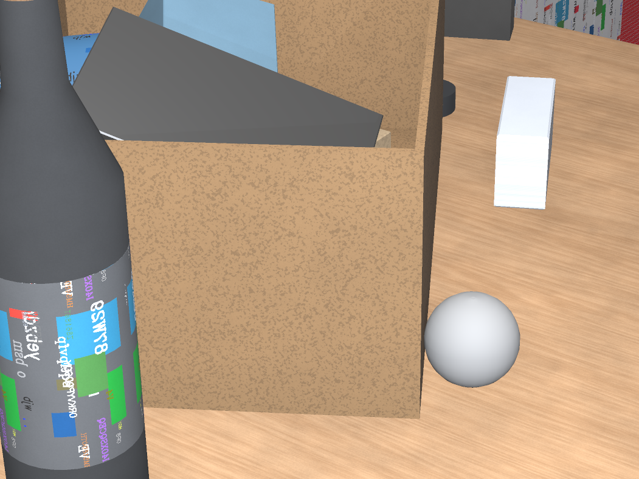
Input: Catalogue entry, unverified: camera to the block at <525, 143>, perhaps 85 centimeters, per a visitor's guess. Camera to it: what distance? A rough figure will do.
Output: 112 centimeters
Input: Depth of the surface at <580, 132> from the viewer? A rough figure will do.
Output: 126 centimeters
